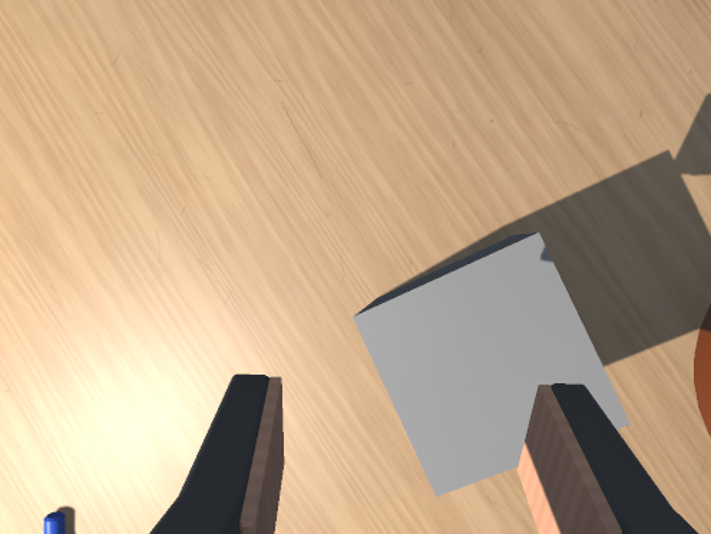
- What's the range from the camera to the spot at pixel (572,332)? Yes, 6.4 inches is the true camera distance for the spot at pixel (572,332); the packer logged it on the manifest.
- 6.4 inches
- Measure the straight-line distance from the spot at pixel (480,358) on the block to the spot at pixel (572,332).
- 1.1 inches
